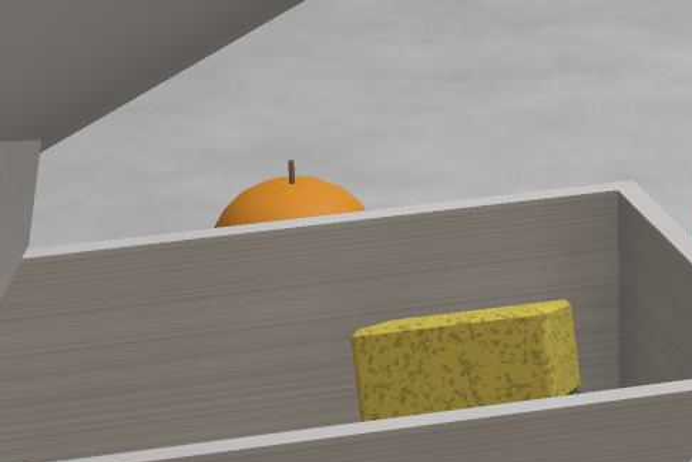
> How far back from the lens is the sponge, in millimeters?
1130 mm
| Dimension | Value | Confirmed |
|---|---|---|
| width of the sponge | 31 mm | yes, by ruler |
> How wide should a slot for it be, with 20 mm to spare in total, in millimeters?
51 mm
